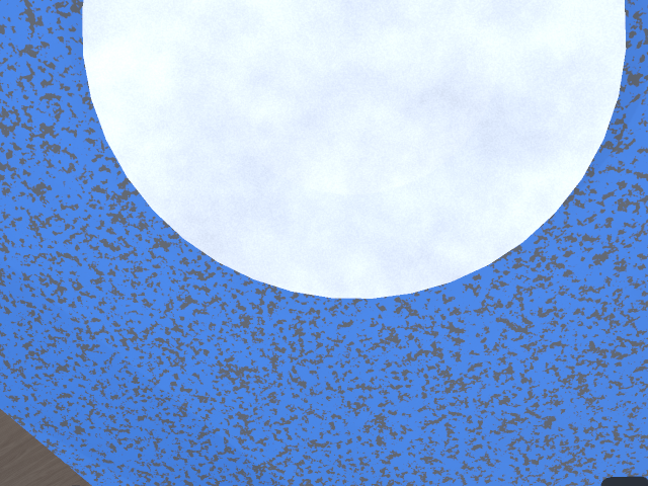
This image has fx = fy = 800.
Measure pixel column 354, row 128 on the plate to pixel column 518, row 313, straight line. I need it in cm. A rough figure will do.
14 cm
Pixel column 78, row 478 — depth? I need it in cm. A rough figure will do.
182 cm
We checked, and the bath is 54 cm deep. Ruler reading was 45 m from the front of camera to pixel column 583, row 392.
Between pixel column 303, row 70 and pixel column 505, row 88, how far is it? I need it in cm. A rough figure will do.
9 cm
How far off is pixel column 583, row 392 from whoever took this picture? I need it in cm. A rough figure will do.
That 45 m doesn't fit this picture. I'd estimate 45 cm.
